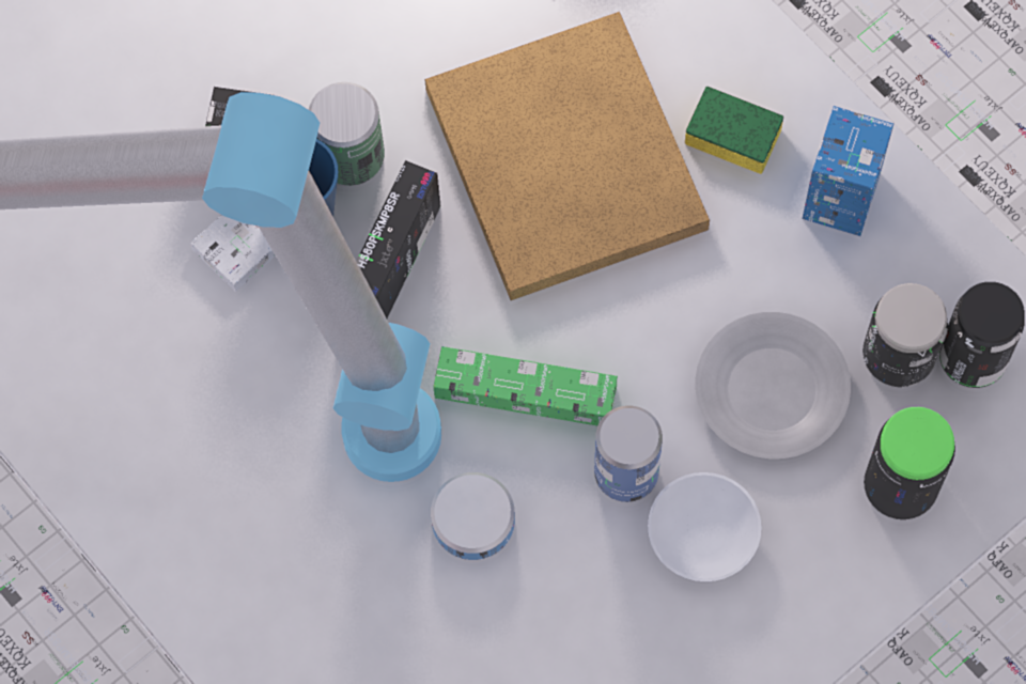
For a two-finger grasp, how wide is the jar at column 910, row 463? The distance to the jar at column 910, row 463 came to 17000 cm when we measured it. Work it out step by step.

17000 cm can't be right, so I'll go by the picture.
Depth: about 276.6 cm
Edge pixels: (874, 447), (944, 478)
Span in the image = sqrt((944 - 874)^2 + (478 - 447)^2) = 77 px
Focal length: about 2840 px
Actual span = depth * span in the image / focal length = 276.6 * 77 / 2840 = 7.5 cm
